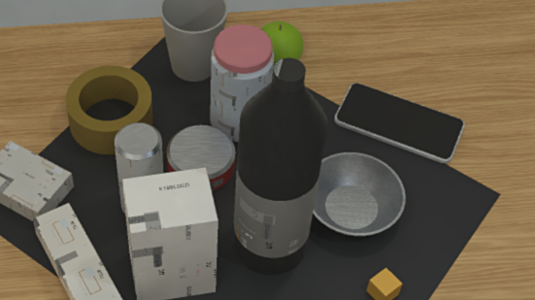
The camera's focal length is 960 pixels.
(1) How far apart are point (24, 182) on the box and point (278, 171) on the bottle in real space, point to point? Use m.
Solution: Roughly 0.357 m.
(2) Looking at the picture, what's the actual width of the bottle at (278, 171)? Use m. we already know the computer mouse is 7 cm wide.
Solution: Roughly 0.085 m.
